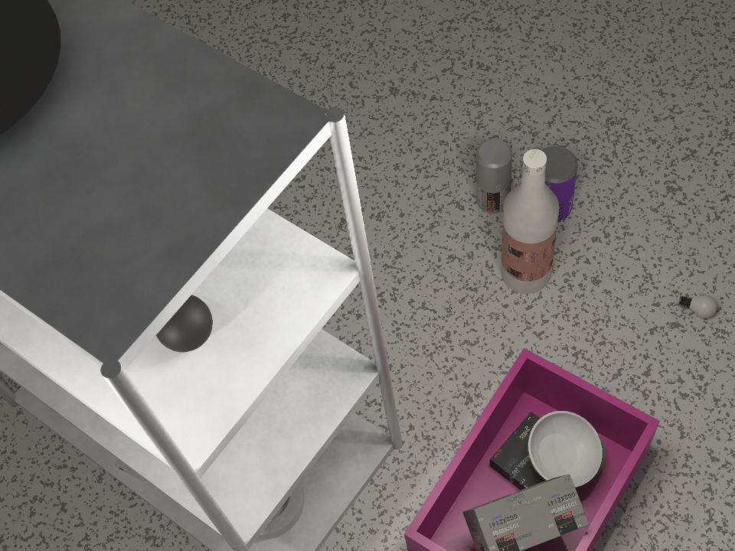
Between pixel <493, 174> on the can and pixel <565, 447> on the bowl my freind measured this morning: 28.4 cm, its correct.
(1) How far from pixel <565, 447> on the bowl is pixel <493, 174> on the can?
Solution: 28.4 cm
